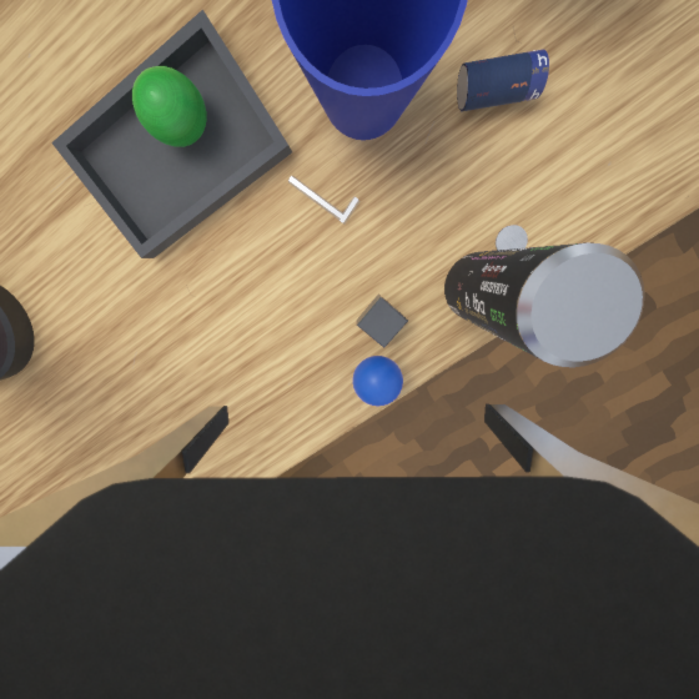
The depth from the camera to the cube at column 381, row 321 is 25.3 centimeters.
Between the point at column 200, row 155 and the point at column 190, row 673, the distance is 29.6 centimeters.
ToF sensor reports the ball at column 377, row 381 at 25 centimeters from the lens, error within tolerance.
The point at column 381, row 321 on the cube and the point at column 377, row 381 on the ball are 4.4 centimeters apart.
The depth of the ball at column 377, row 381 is 25 centimeters.
